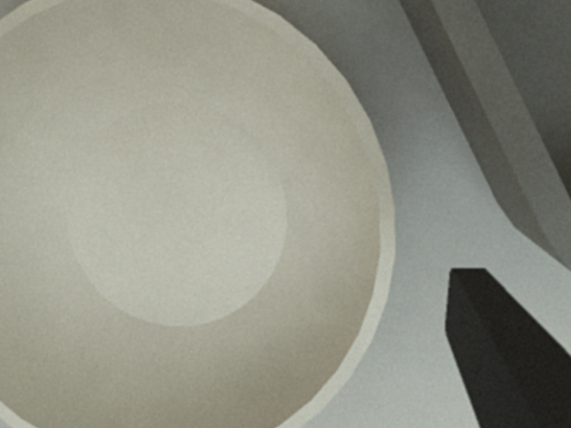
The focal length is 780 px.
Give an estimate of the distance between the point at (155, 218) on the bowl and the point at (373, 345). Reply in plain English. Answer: Straight-line distance, the point at (155, 218) on the bowl to the point at (373, 345): 63 mm.
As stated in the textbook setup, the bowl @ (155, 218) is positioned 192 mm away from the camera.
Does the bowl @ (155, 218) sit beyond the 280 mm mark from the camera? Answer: No
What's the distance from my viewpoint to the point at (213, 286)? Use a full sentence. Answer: The point at (213, 286) is at a depth of 192 mm.
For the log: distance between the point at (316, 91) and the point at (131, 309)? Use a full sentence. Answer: Between the point at (316, 91) and the point at (131, 309), the distance is 75 mm.
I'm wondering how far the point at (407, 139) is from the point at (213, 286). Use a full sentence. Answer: The segment joining the point at (213, 286) and the point at (407, 139) has a length of 60 mm.
